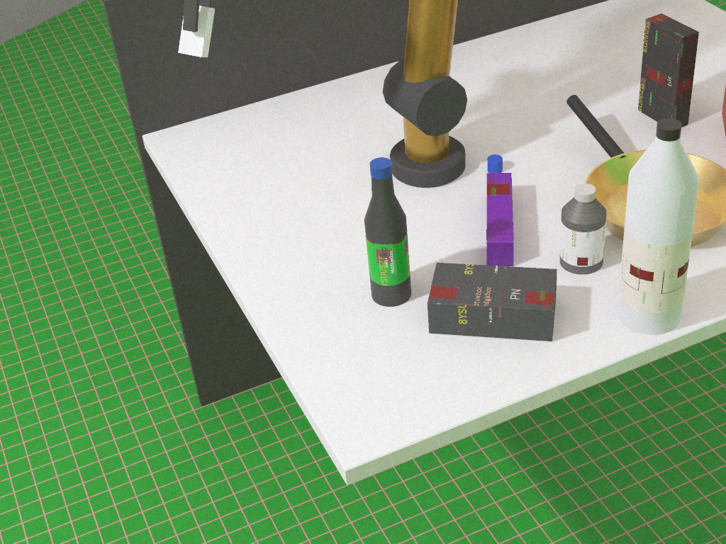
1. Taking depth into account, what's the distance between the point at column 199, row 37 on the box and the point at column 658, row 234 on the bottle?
0.68 metres
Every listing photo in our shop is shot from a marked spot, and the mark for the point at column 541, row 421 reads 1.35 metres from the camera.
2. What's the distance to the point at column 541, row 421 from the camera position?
1.35 metres
